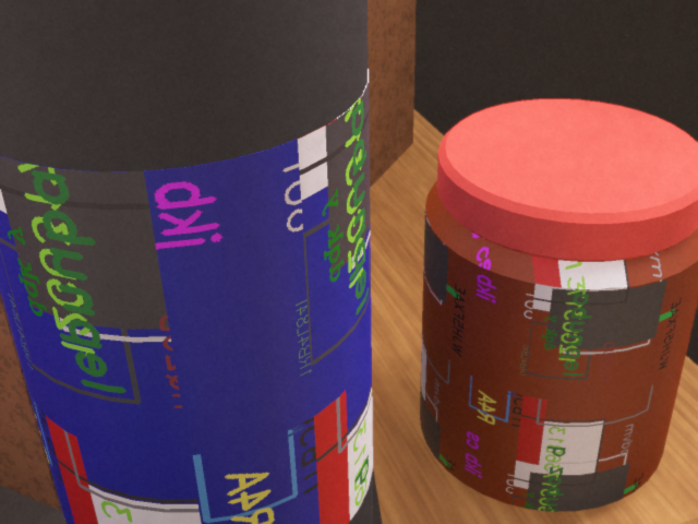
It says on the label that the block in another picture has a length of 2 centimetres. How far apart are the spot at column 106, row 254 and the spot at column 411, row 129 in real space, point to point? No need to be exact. About 36 centimetres.
